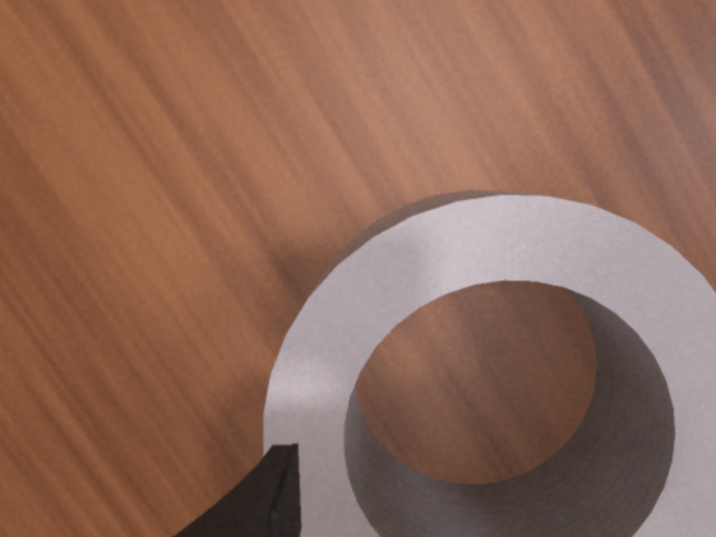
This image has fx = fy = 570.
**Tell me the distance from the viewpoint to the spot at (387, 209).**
Its depth is about 17 cm.

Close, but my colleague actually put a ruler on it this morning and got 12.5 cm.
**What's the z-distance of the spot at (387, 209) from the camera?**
That's 12.5 cm.

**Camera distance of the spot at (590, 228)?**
8.9 cm.

